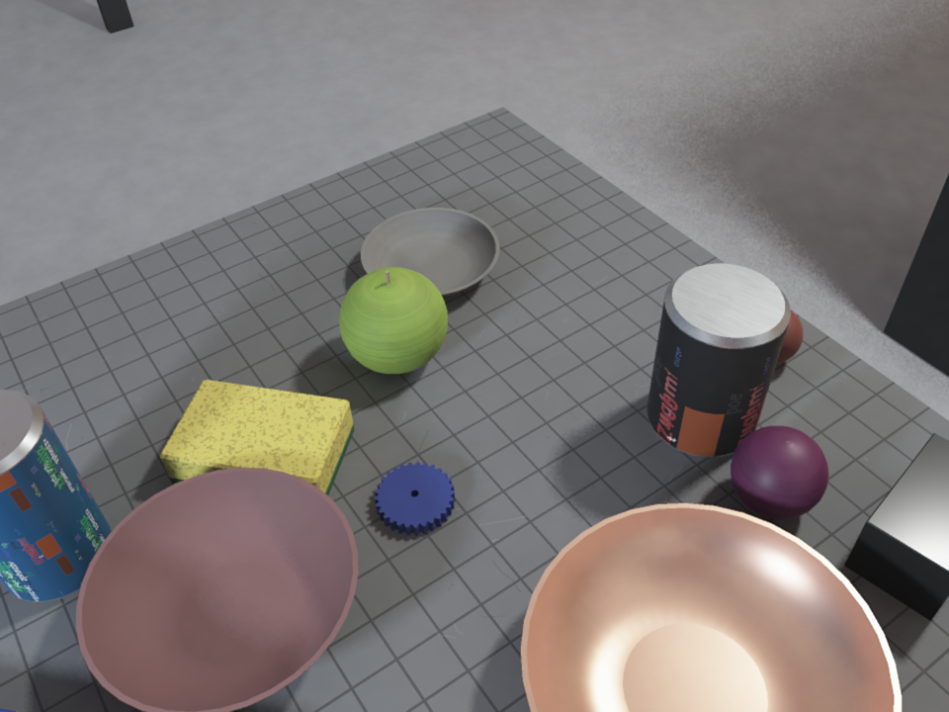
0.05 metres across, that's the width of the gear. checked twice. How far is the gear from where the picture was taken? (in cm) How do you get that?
Actual size ≈ 5.0 cm, as given
Edges: (375, 498), (454, 498)
Size in the image = 454 - 375 = 79 px
Focal length ≈ 890 px
Distance = focal length · actual size / size in the image = 890 · 5.0 / 79 = 56.3 cm
